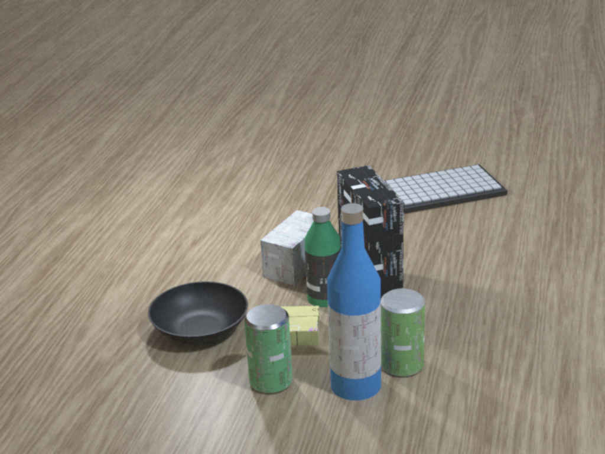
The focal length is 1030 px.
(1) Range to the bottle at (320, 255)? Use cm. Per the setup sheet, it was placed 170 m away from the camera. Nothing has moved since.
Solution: 170 m can't be right. It looks like about 170 centimeters.
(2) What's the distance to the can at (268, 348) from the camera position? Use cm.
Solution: ~151 centimeters.
